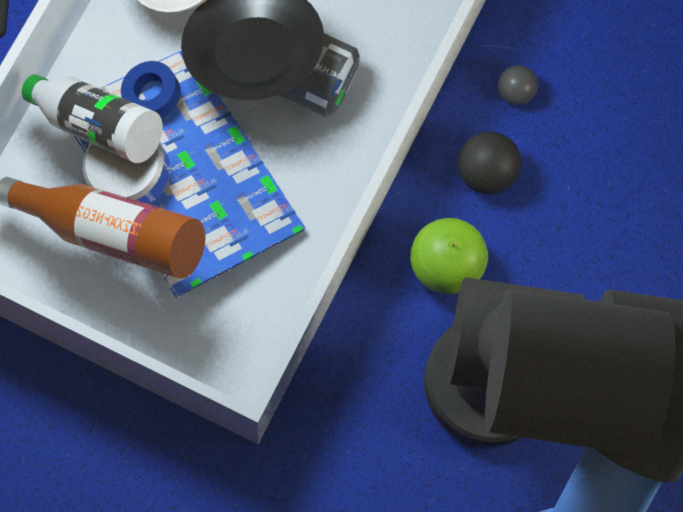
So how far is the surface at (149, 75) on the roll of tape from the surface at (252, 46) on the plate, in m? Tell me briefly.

Around 0.11 m, point to point.

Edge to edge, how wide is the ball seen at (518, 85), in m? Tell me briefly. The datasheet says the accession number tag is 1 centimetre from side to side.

0.04 m, roughly.

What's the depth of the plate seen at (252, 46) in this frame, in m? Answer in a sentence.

Its depth is about 1.7 m.

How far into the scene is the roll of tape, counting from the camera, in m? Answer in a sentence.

The camera is 1.71 m from the roll of tape.

